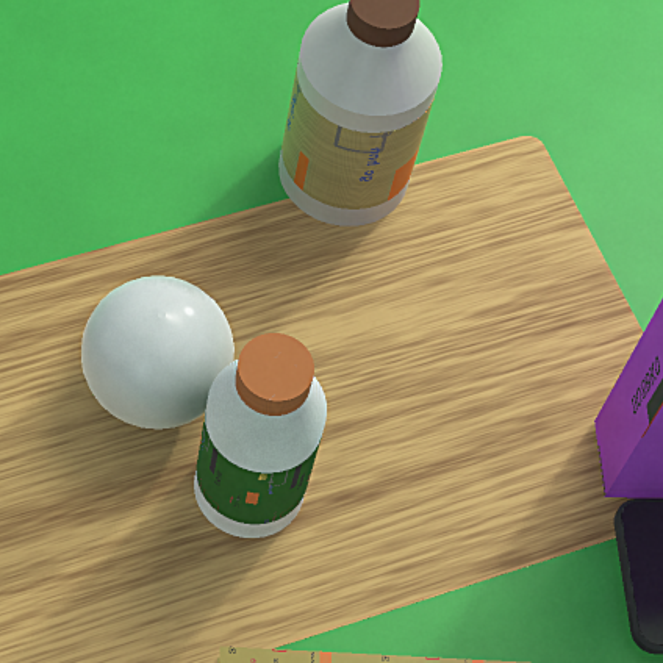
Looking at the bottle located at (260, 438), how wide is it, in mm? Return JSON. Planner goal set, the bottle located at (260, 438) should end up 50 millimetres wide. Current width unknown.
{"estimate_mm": 47}

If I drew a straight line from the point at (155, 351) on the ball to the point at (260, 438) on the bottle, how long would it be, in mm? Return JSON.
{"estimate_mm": 70}

